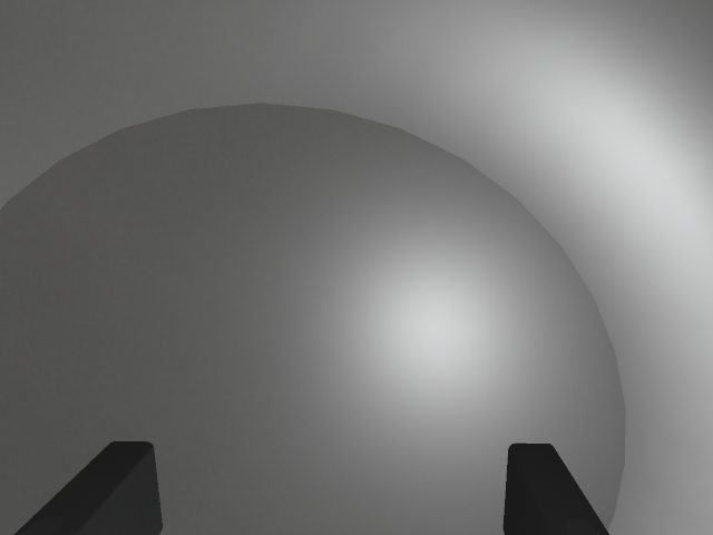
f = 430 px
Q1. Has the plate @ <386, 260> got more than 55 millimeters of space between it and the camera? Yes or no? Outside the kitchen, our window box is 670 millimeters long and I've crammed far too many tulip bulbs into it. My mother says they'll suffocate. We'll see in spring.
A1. yes

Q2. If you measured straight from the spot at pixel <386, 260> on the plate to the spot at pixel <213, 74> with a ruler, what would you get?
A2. 42 millimeters

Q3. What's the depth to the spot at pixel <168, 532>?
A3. 90 millimeters

